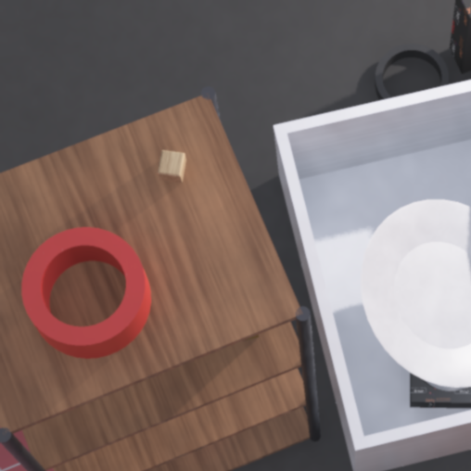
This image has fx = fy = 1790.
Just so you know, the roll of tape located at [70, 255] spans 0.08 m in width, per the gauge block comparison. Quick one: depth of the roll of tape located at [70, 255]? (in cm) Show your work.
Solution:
Actual size ≈ 8.0 cm (from the question)
Edge pixels: (29, 315), (143, 270)
Apparent size = √((143 − 29)² + (315 − 270)²) = 123 px
Distance from the camera = focal length × actual size / apparent size = 1790 × 8.0 / 123 = 116.4 cm
